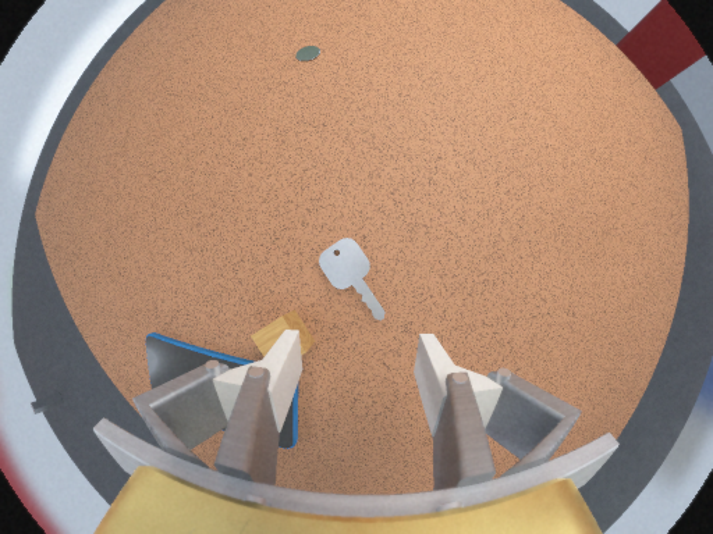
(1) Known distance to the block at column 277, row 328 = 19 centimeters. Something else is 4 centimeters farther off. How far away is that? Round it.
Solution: 23 centimeters
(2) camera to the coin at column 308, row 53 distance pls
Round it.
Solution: approximately 23 centimeters
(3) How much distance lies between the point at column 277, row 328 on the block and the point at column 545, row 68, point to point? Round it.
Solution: approximately 47 centimeters
